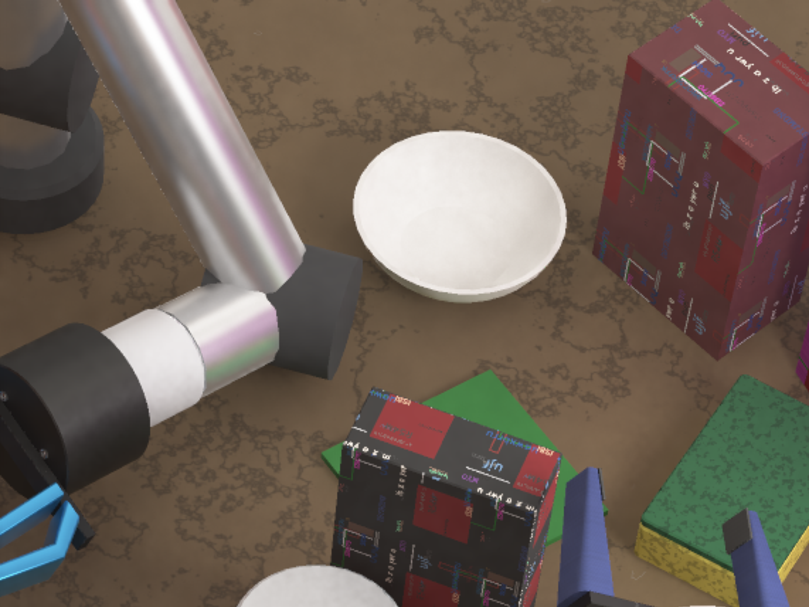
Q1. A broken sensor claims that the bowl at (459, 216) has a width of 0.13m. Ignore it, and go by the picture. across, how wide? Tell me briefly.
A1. Roughly 0.1m.

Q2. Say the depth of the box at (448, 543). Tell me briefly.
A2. Somewhere near 1.63m.

